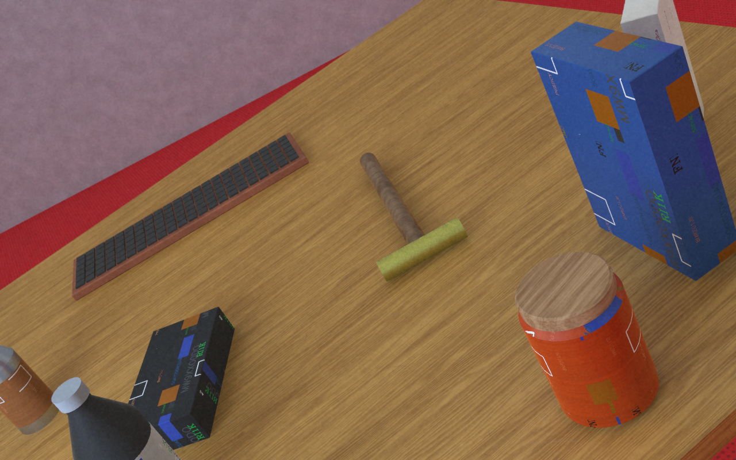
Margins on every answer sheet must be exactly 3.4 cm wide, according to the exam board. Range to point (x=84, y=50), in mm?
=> 4279 millimeters
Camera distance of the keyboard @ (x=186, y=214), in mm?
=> 1410 millimeters
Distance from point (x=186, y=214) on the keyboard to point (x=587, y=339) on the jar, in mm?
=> 898 millimeters
